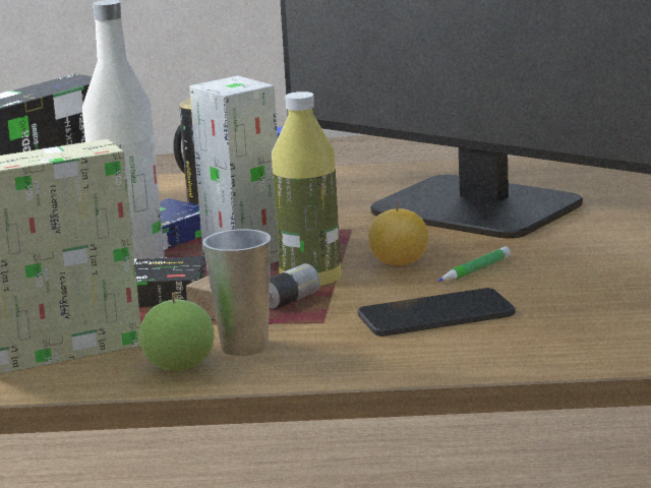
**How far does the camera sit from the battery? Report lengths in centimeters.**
181

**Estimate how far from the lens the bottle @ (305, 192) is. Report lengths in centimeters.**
184

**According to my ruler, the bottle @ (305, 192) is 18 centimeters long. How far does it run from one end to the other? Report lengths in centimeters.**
18

